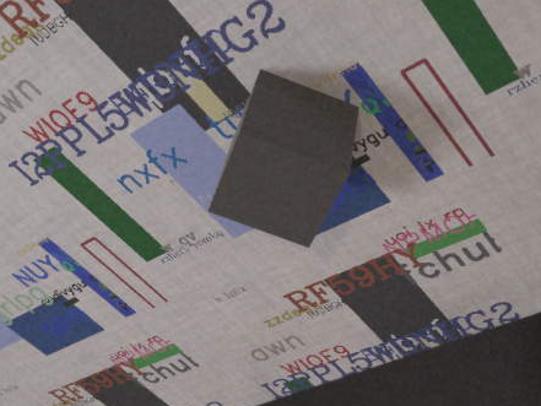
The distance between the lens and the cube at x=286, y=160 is 277 mm.
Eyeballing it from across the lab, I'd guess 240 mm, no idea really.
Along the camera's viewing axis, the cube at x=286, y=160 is 277 mm out.
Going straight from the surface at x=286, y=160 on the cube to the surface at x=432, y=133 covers 69 mm.
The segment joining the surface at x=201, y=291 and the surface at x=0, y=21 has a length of 164 mm.
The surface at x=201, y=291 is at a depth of 398 mm.
